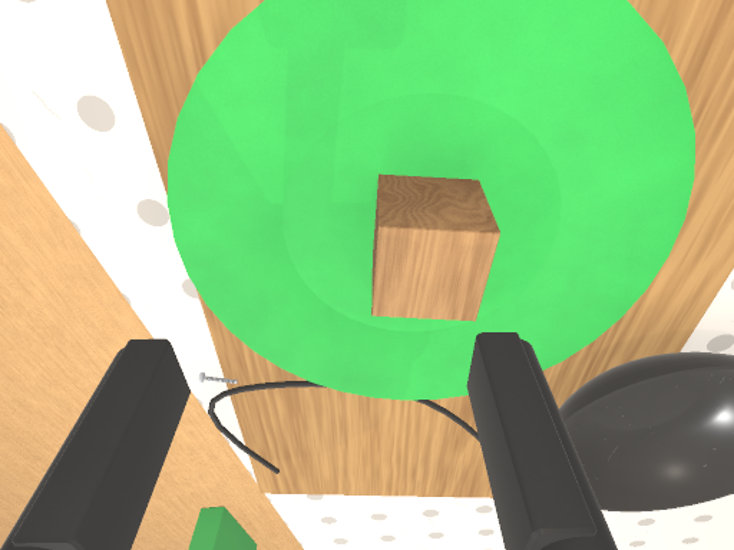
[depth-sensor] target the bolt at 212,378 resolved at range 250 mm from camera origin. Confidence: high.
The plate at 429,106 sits 155 mm from the camera.
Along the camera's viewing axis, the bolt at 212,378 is 250 mm out.
